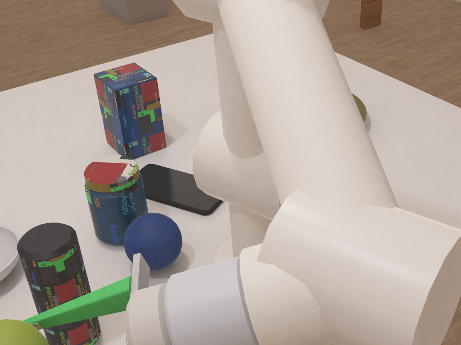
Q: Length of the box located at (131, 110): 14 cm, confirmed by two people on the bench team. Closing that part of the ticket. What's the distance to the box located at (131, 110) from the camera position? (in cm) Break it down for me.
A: True size: about 14.0 cm (your figure)
Edges: (123, 65), (141, 156)
Size in pixels = sqrt((141 - 123)^2 + (156 - 65)^2) = 93 px
Focal length: about 620 px
Distance from the camera = focal length * true size / size in pixels = 620 * 14.0 / 93 = 93.3 cm
